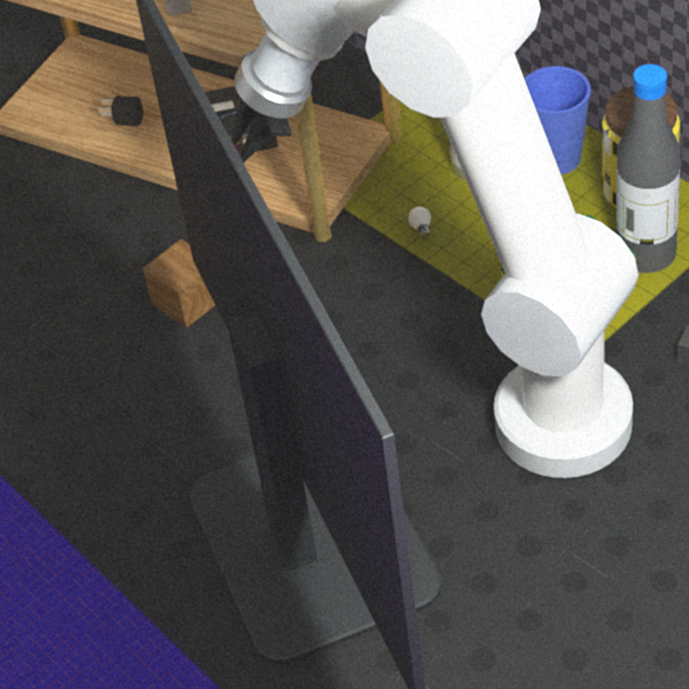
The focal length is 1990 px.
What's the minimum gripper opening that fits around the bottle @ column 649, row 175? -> roughly 0.06 metres
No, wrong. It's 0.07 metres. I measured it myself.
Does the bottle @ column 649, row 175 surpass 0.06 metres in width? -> yes
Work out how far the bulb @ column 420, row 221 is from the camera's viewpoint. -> roughly 2.39 metres
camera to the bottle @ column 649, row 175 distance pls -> roughly 2.23 metres
